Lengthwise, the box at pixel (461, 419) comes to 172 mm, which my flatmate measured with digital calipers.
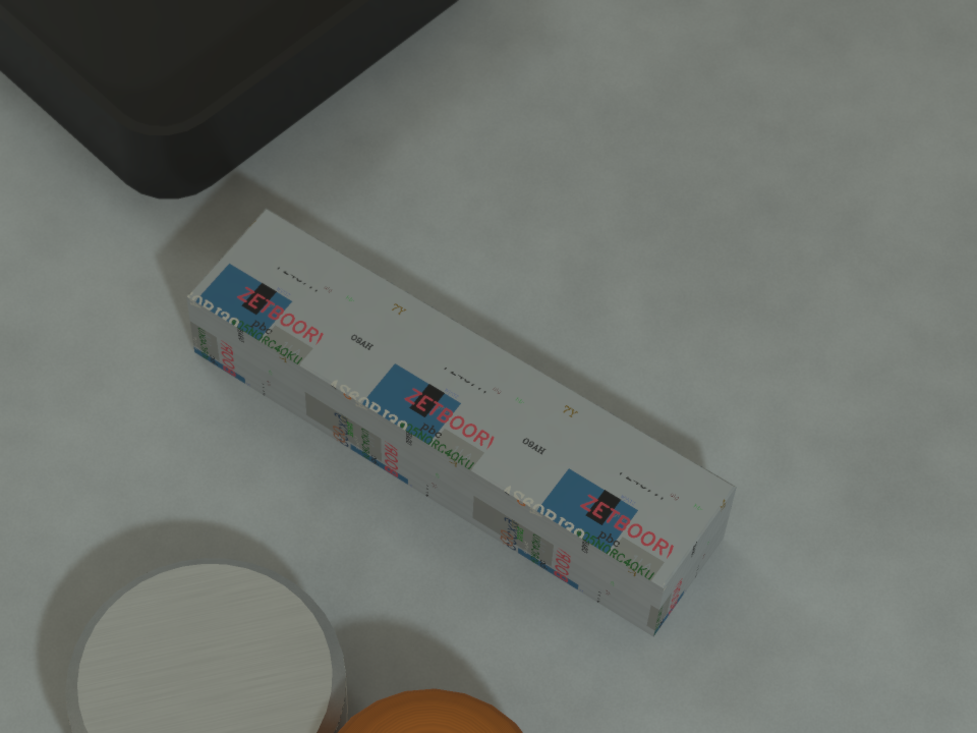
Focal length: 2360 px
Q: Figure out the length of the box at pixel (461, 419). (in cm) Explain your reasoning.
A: Actual size ≈ 17.2 cm (as stated)
No estimate is needed, so the answer is 17.2 cm.
